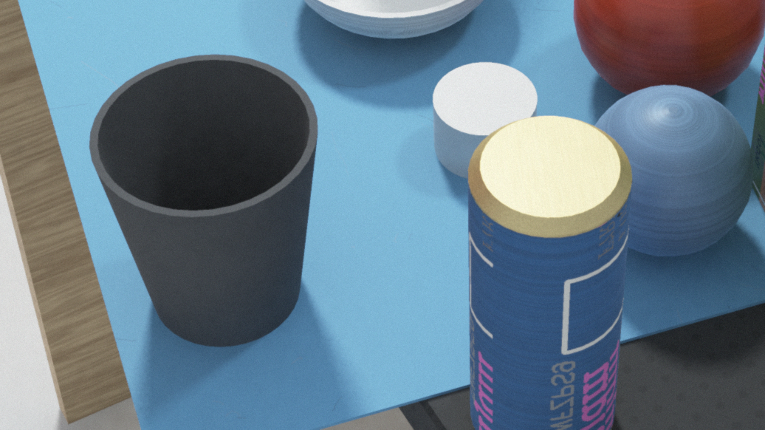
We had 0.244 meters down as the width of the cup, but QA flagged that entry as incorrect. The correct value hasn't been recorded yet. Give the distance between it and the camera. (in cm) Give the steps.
True size ≈ 7.6 cm
Opposite edges: (125, 237), (314, 156)
Size in the image = √((314 - 125)² + (237 - 156)²) = 206 px
Focal length ≈ 1990 px
Distance = focal length × true size / size in the image = 1990 × 7.6 / 206 = 73.4 cm
